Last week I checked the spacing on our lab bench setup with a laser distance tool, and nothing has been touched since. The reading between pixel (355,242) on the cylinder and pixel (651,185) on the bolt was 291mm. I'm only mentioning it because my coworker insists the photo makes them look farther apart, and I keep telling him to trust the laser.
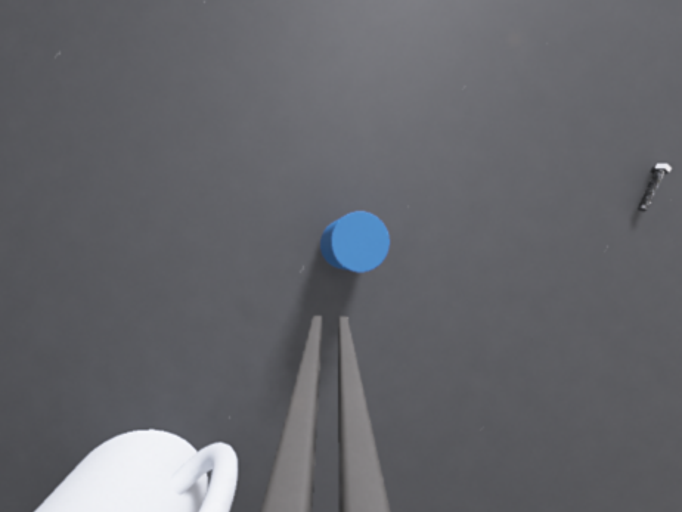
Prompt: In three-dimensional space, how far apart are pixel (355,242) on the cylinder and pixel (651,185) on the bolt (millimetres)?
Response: 291mm

